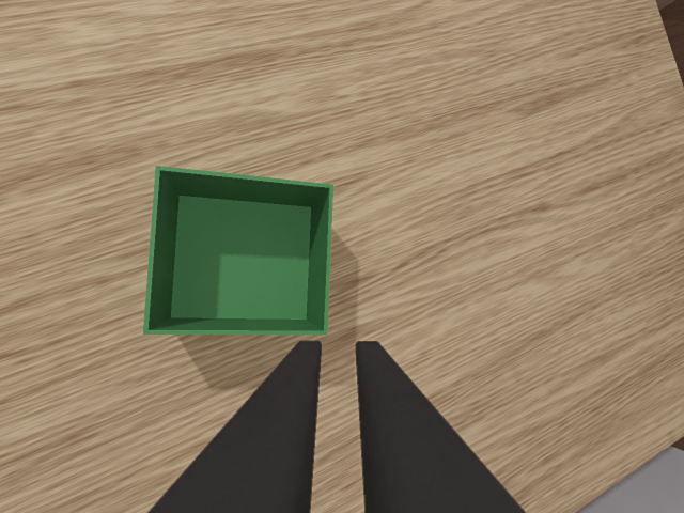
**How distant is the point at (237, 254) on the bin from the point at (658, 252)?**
Just about 436 mm.

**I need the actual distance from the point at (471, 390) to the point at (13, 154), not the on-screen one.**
It's about 397 mm.

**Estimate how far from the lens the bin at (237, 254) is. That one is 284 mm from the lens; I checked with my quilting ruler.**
The camera is 284 mm from the bin at (237, 254).

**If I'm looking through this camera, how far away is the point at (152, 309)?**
It's 212 mm away.

